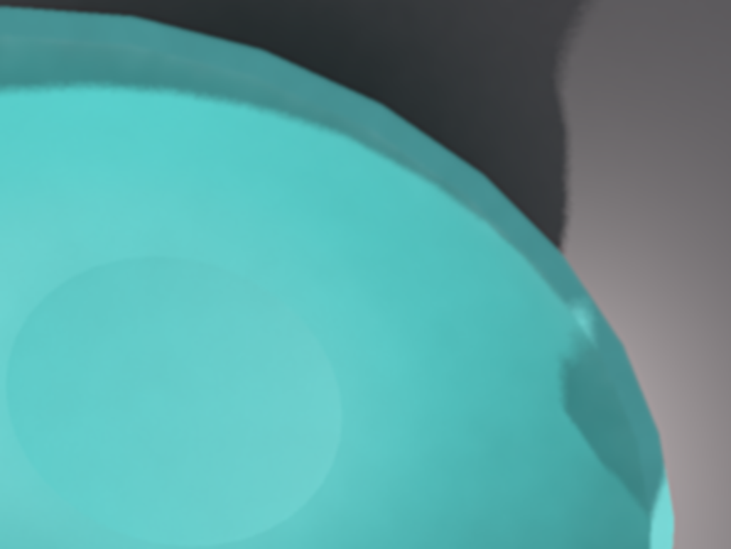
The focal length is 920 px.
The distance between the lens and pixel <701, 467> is 0.187 metres.
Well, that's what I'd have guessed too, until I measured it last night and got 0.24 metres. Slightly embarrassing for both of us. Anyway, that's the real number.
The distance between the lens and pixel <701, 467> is 0.24 metres.
